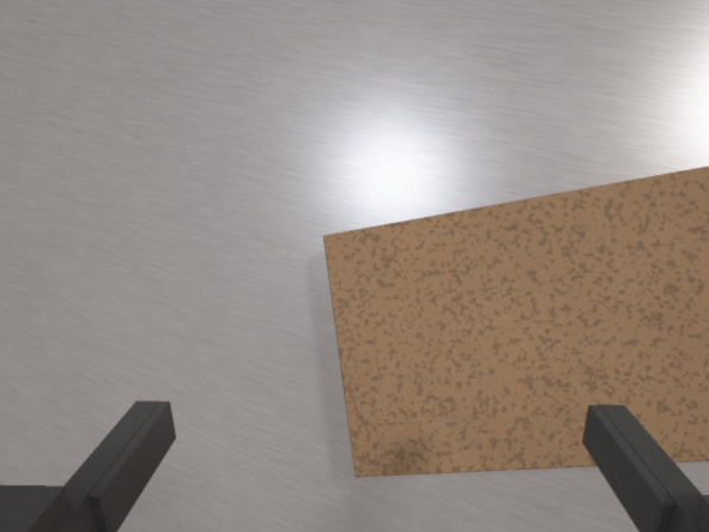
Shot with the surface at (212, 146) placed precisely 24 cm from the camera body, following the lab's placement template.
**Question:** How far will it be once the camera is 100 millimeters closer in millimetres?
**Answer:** 140 millimeters.

